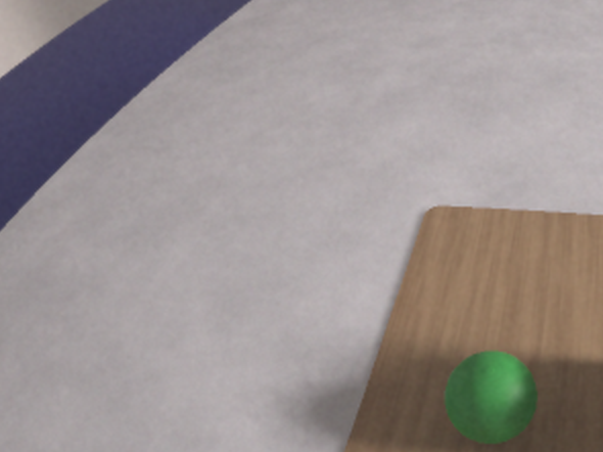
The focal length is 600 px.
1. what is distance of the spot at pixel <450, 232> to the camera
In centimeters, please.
37.5 centimetres
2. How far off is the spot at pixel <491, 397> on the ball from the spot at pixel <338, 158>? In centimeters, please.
28 centimetres
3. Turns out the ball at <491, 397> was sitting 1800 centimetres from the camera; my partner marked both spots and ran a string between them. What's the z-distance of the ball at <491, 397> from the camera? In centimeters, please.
It looks closer to 23.2 centimetres, so I'd double-check that 1800 centimetres.
